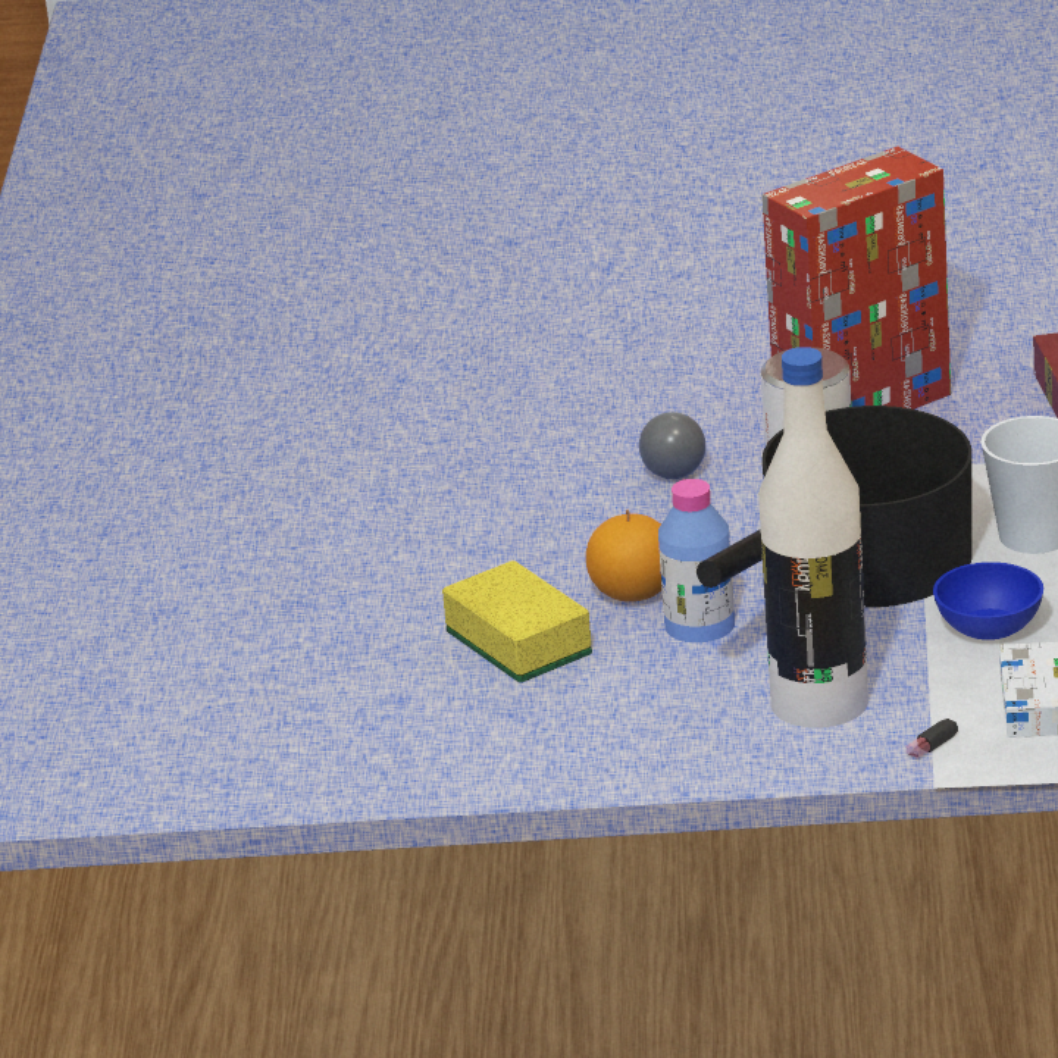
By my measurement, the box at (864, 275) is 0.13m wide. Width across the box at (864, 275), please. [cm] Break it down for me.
Actual size ≈ 13.0 cm, as given
So the width is 13.0 cm.
